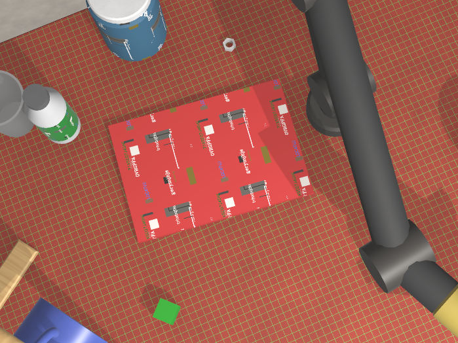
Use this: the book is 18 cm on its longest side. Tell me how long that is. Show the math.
Real size = 18.0 cm (given)
No estimate is needed, so the answer is 18.0 cm.
